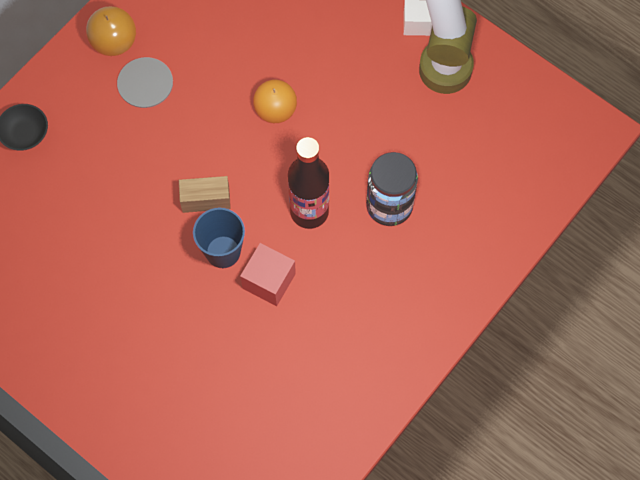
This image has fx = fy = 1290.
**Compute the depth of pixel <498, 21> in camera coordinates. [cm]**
~286 cm.

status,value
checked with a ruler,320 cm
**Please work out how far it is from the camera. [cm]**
320 cm.

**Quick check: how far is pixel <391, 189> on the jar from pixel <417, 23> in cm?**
~38 cm.

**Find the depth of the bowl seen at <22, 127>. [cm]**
~227 cm.

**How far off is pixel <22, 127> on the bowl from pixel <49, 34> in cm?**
~77 cm.

